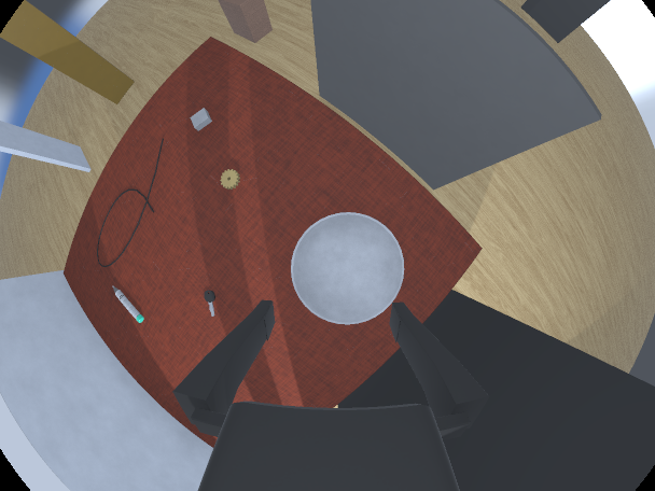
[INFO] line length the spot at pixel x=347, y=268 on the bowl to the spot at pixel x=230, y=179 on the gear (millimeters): 242
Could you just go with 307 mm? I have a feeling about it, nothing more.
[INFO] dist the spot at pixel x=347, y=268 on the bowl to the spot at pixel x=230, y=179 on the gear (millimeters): 242
